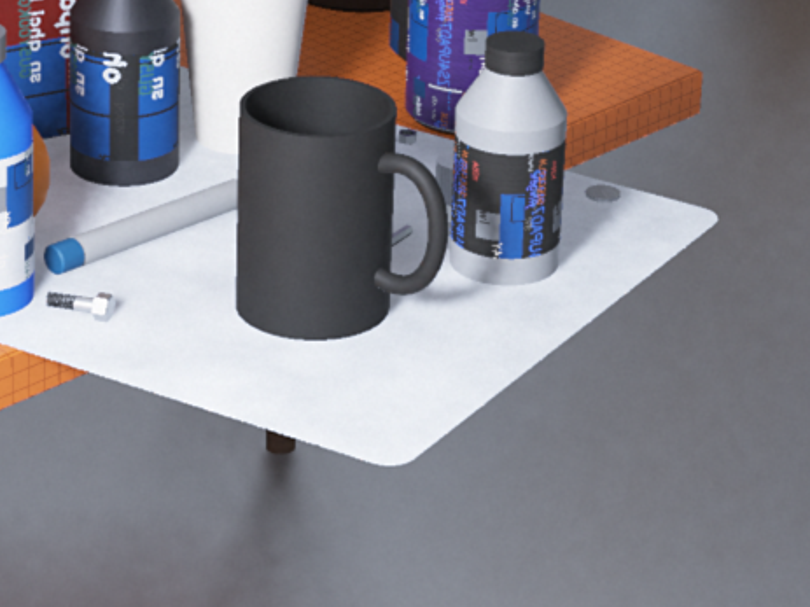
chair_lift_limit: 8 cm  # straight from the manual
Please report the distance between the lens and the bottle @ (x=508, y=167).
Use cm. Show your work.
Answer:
True size ≈ 13.1 cm
Endpoints: (503, 284), (515, 31)
Apparent size = √((515 - 503)² + (284 - 31)²) = 253 px
Focal length ≈ 3300 px
Distance = focal length × true size / apparent size = 3300 × 13.1 / 253 = 170.9 cm
